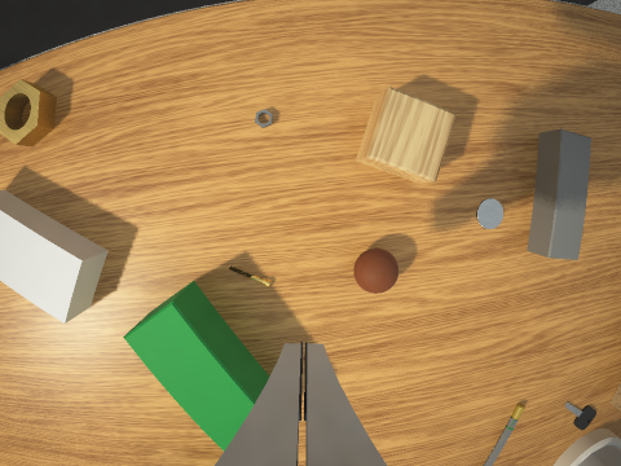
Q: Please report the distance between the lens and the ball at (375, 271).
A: 209 millimetres
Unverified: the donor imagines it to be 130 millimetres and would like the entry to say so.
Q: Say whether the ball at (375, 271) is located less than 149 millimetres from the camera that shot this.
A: no
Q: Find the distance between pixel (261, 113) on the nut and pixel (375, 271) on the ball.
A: 111 millimetres
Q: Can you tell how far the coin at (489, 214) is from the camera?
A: 232 millimetres
